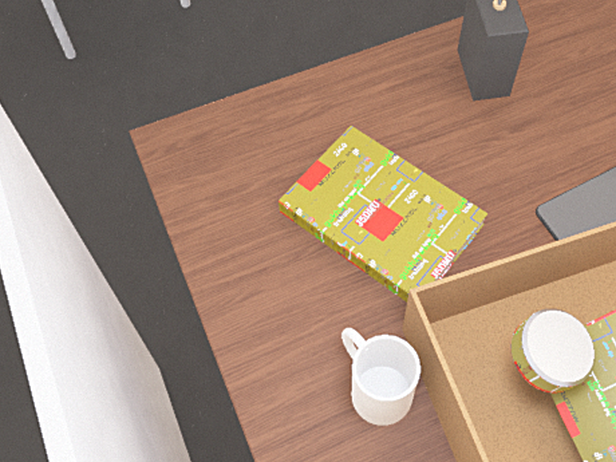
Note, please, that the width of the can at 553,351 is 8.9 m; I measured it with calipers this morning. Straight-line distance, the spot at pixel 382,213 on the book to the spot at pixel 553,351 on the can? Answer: 29 cm.
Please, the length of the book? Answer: 22.6 cm.
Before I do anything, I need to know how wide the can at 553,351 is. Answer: That 8.9 m doesn't fit this picture. I'd estimate 8.9 cm.
